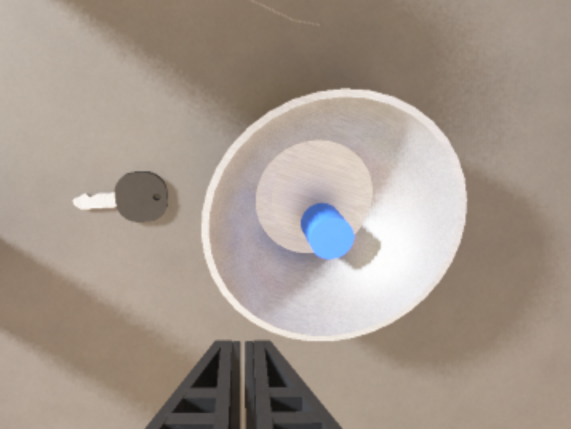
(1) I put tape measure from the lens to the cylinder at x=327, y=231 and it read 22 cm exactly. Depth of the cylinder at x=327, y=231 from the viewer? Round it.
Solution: 22 cm
